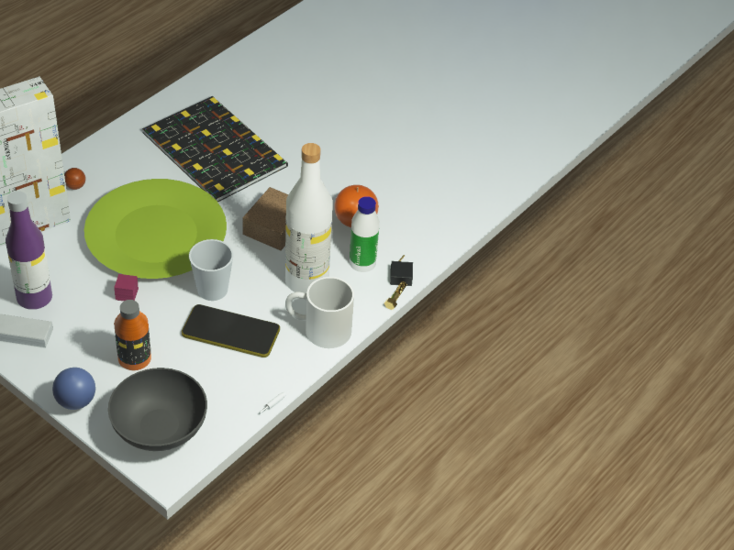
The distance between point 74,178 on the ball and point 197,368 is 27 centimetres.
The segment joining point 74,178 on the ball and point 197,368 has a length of 27 centimetres.
